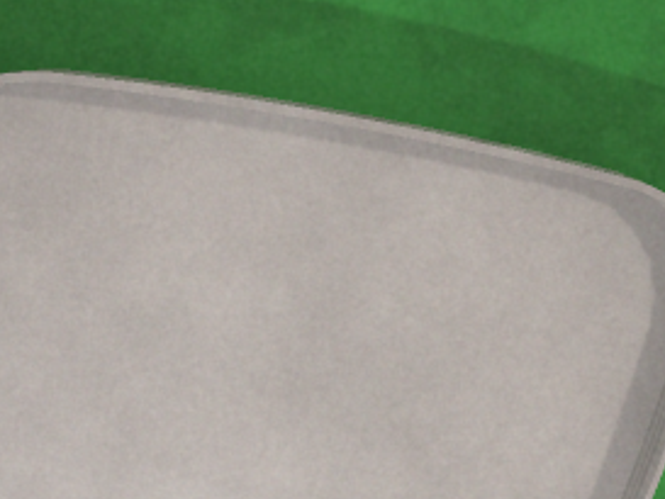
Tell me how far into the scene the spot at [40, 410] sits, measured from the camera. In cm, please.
20.8cm

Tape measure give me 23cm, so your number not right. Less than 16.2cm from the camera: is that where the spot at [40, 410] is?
no

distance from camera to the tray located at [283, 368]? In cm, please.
23.2cm

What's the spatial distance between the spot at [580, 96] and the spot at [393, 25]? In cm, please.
5.7cm

